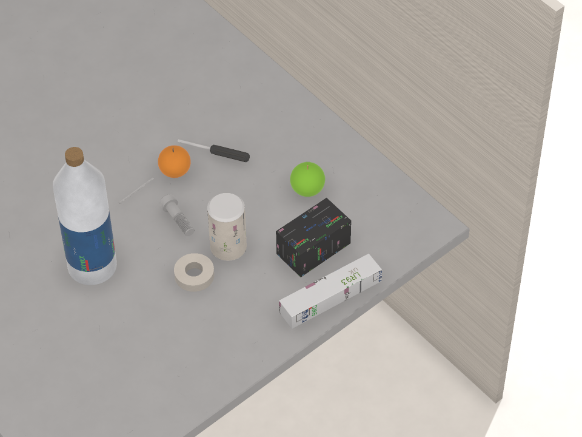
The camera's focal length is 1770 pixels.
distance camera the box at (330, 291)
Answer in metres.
3.1 m
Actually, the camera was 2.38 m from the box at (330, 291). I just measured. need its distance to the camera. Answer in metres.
2.38 m
